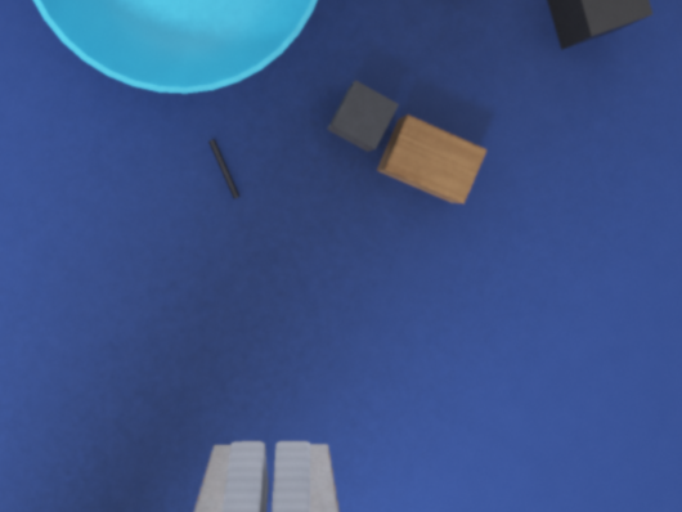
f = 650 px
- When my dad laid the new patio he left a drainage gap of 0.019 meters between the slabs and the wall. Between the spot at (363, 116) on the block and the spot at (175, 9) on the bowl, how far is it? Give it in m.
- 0.129 meters
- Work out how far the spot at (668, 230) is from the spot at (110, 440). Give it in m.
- 0.389 meters
